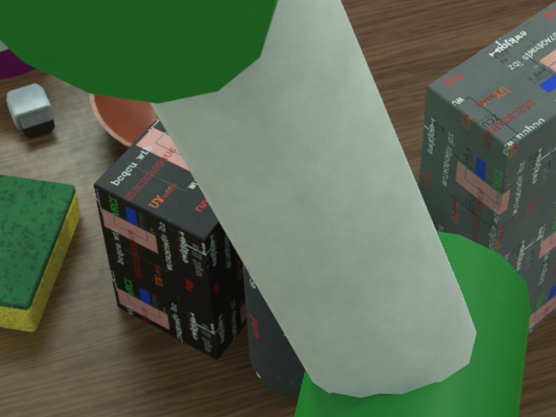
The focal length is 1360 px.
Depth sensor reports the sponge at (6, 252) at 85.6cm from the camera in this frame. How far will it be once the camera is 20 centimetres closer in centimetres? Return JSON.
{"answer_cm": 65.6}
